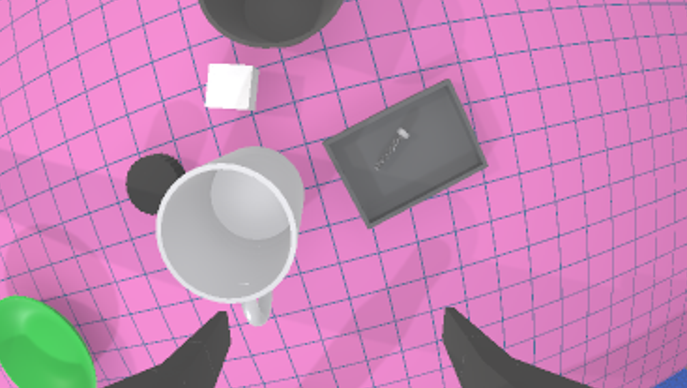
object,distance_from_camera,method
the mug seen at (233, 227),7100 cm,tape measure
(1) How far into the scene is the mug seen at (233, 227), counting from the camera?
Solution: Roughly 31.5 cm. The 7100 cm figure must have the wrong number or unit.
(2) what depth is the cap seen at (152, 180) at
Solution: Estimated at 28.7 cm.
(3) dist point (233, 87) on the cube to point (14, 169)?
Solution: Estimated: 24 cm.
